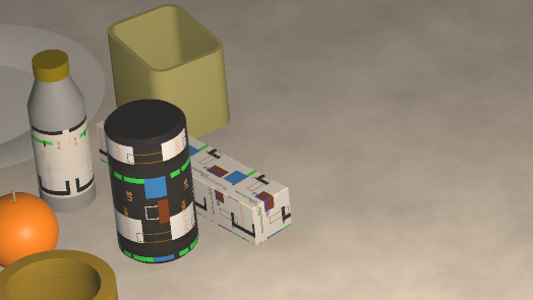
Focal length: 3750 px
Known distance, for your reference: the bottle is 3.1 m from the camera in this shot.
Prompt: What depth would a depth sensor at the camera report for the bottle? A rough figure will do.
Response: 3.1 m

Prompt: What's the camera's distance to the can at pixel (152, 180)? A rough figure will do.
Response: 3 m

